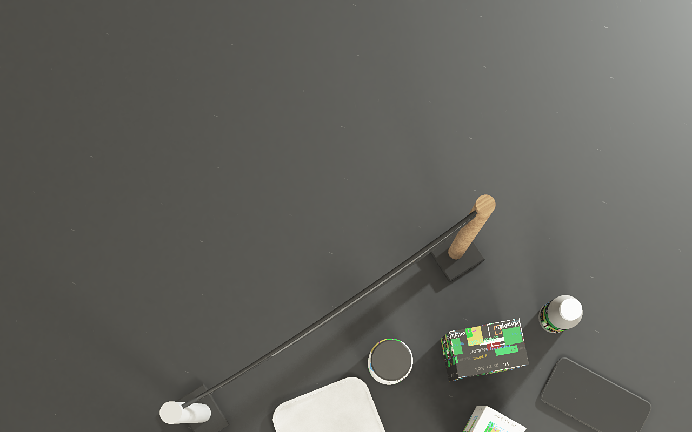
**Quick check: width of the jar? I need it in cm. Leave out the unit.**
6

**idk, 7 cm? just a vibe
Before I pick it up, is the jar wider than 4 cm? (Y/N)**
Y.

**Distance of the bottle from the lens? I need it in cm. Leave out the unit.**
166

